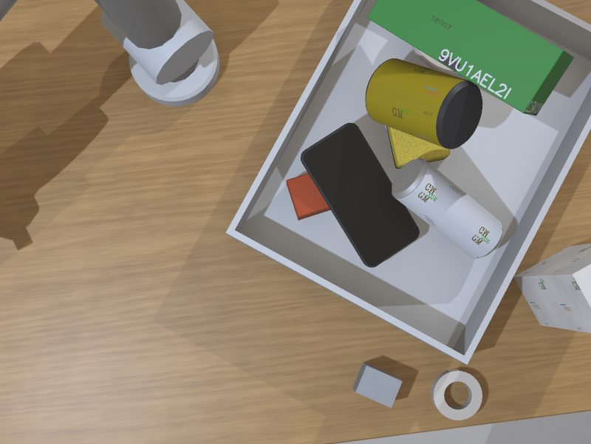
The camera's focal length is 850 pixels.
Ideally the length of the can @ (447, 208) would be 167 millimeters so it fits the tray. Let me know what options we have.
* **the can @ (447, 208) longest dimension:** 140 millimeters.
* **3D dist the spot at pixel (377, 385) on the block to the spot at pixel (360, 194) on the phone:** 214 millimeters.
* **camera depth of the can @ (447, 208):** 922 millimeters.
